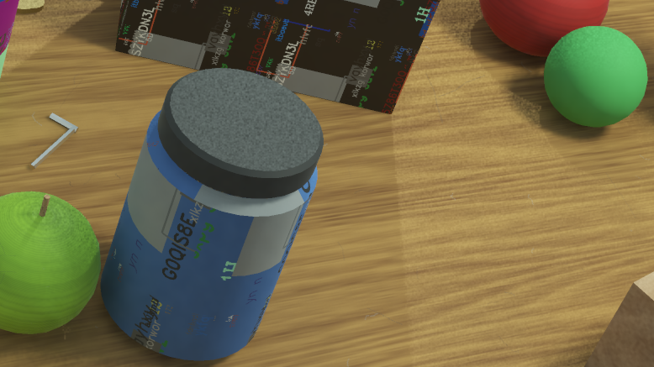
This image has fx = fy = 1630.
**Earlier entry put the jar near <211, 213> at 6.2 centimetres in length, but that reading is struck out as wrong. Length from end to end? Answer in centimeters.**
12.5 centimetres

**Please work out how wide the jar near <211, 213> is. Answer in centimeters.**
7.1 centimetres

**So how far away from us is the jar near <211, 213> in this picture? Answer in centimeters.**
64.2 centimetres

